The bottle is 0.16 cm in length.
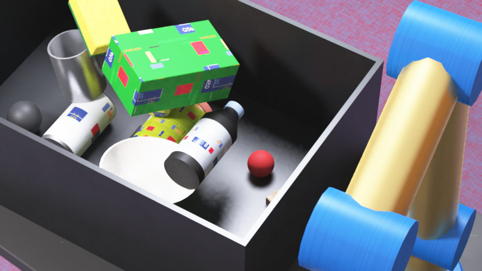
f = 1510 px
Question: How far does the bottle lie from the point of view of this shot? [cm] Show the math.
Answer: 0.16 cm can't be right, so I'll go by the picture.
Actual span ≈ 16.1 cm
Opposite edges: (174, 181), (239, 103)
Span in pixels = √((239 - 174)² + (181 - 103)²) = 102 px
Depth = focal length × actual span / span in pixels = 1510 × 16.1 / 102 = 238.3 cm
